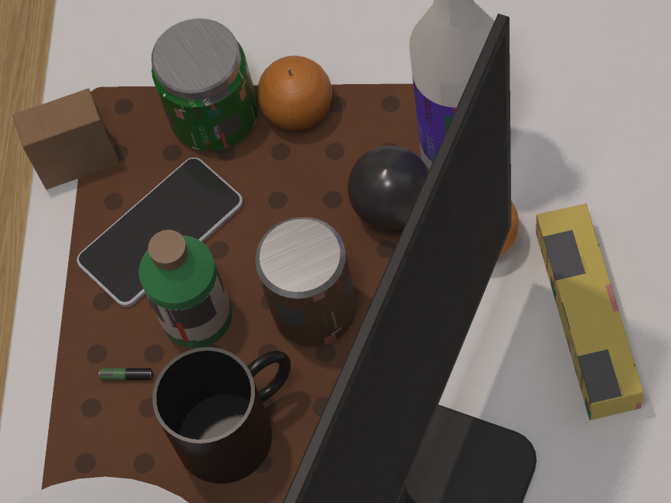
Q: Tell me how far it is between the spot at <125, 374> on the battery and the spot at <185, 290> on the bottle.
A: They're about 0.12m apart.
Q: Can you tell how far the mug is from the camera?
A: Estimated at 1.42m.
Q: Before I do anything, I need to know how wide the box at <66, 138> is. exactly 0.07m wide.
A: It's 0.07m.
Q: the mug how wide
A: 0.09m wide.
